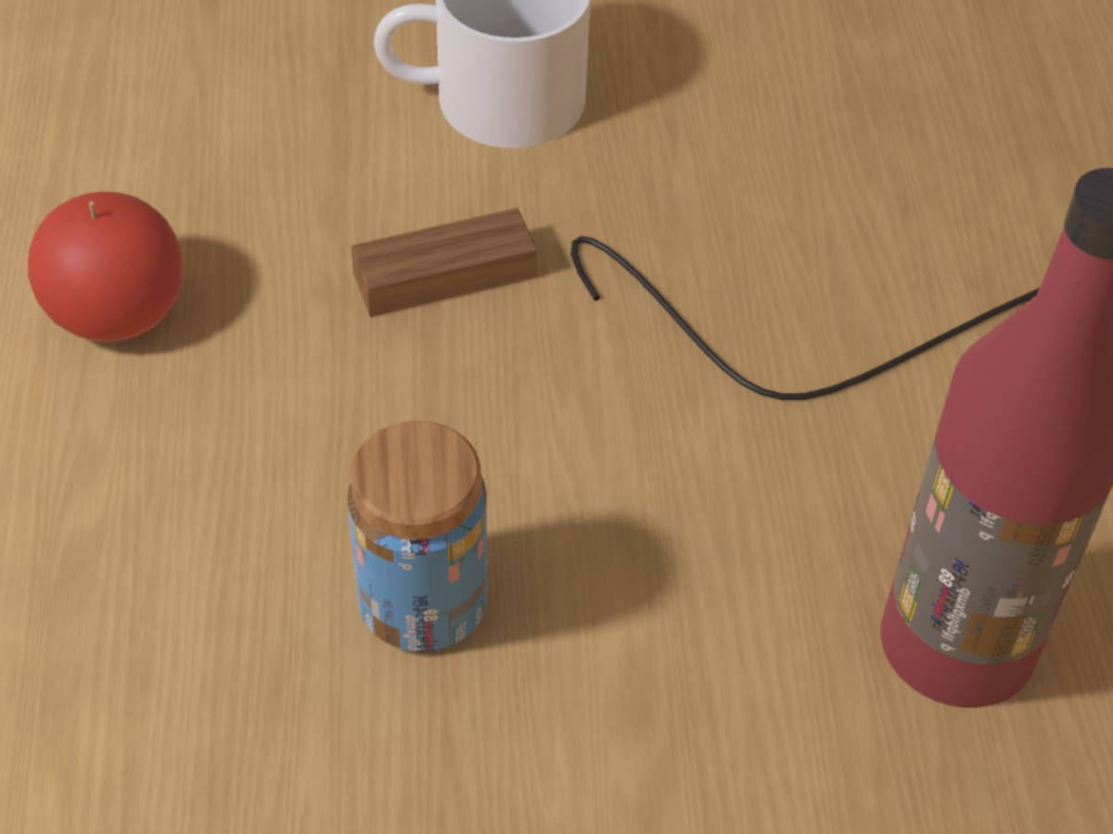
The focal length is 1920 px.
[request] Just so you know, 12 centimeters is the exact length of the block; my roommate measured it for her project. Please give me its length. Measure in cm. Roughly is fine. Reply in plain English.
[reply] From what you told me, 12 centimeters.
